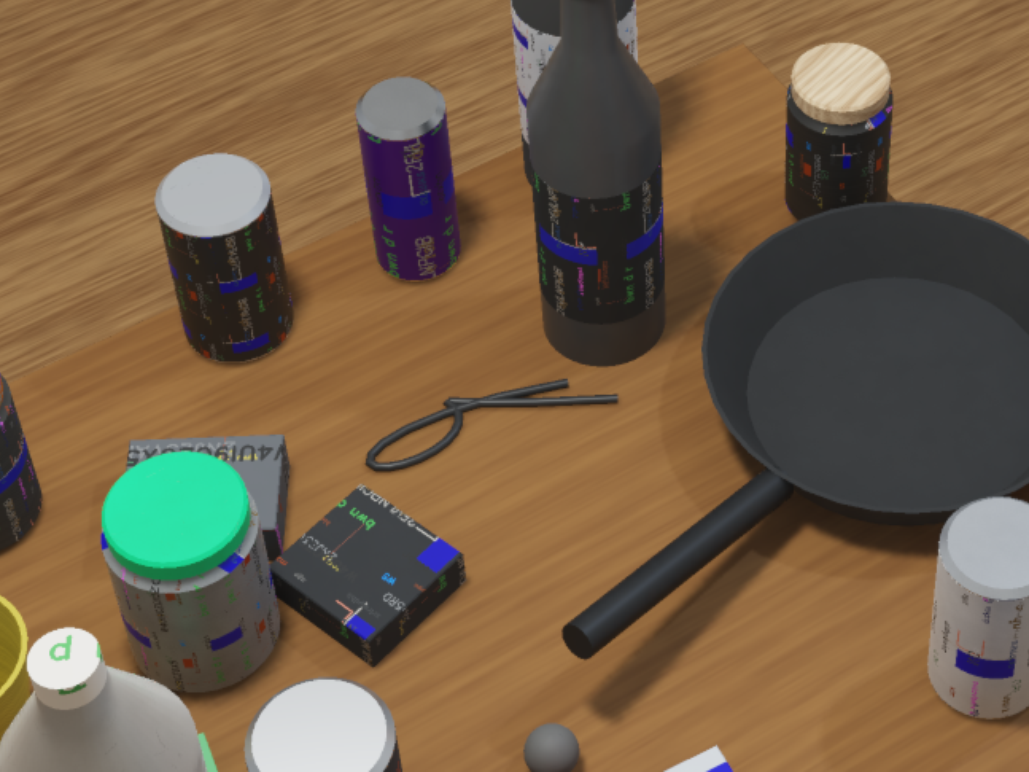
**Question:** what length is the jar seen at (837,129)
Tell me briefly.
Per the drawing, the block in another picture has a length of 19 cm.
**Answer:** The overall length of the jar seen at (837,129) works out to 10 cm.

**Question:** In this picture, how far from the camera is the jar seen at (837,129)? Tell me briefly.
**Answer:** The range from the camera to the jar seen at (837,129) is 164 cm.

